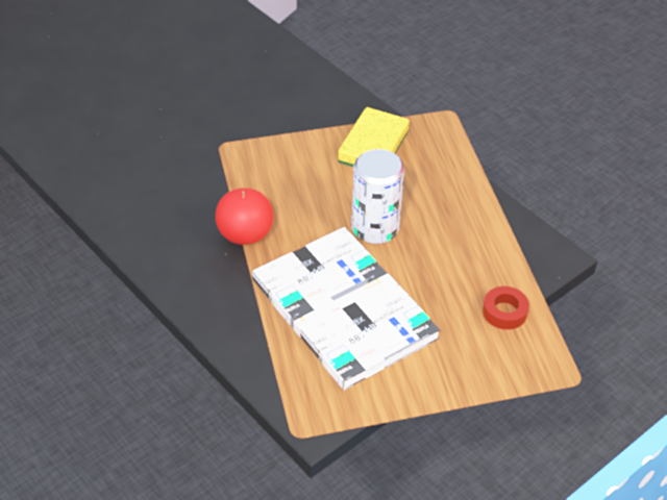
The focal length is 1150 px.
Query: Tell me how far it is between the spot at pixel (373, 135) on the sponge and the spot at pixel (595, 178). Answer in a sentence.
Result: A string stretched from the spot at pixel (373, 135) on the sponge to the spot at pixel (595, 178) would measure 139 cm.
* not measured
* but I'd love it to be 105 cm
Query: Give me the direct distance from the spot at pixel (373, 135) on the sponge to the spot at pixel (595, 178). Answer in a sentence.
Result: Between the spot at pixel (373, 135) on the sponge and the spot at pixel (595, 178), the distance is 139 cm.
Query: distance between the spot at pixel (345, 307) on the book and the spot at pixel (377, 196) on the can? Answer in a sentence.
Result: The spot at pixel (345, 307) on the book and the spot at pixel (377, 196) on the can are 15 cm apart.
